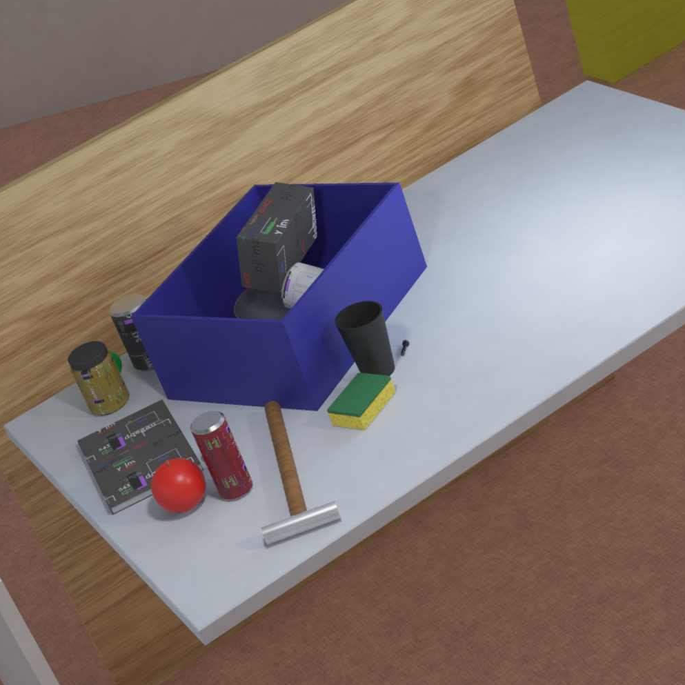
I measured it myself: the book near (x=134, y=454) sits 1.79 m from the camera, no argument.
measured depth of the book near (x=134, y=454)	1.79 m
